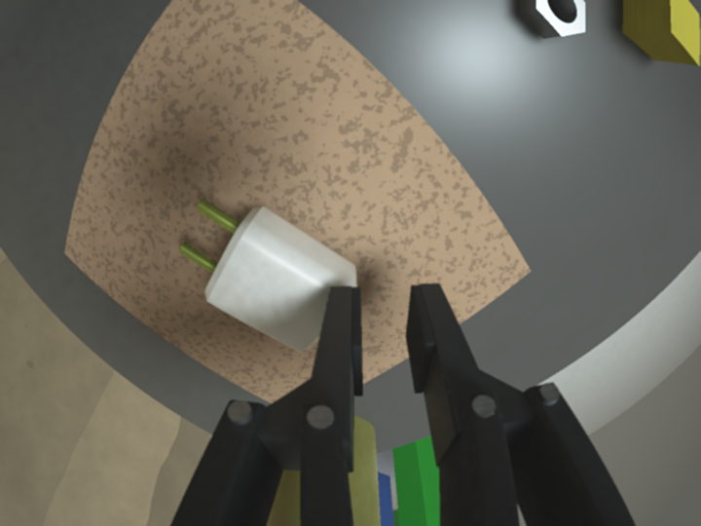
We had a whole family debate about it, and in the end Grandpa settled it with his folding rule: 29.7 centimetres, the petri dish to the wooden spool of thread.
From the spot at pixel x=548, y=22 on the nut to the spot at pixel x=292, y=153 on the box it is 11.2 centimetres.
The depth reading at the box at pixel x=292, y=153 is 8.8 centimetres.
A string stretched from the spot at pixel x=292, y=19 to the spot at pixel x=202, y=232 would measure 8.1 centimetres.
